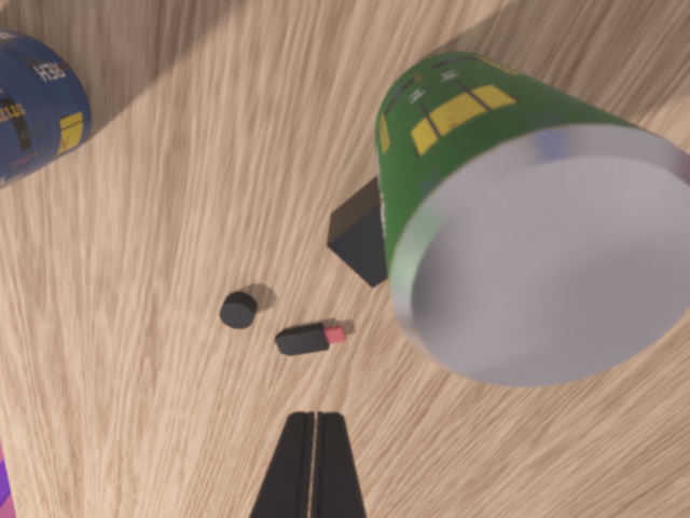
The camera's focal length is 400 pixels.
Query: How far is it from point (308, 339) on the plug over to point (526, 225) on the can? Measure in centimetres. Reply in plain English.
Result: Roughly 19.3 cm.
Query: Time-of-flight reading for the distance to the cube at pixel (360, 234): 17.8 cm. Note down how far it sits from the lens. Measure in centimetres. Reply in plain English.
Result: It's 17.8 cm away.
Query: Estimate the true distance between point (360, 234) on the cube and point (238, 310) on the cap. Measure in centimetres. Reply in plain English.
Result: Straight line: 9.7 cm.
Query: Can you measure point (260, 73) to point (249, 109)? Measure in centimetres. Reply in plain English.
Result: I get 1.6 cm.
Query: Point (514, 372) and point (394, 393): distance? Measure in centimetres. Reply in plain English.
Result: Straight line: 20.2 cm.
